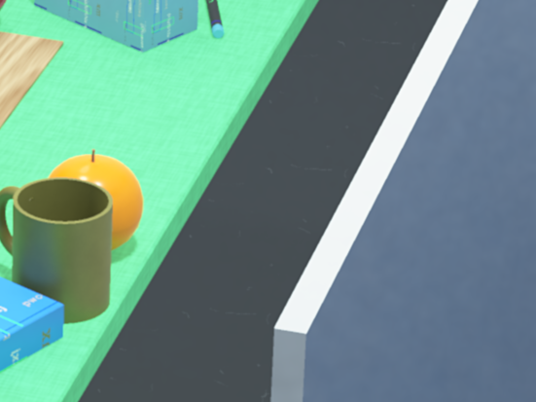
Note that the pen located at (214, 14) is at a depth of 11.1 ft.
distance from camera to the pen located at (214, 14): 11.1 ft
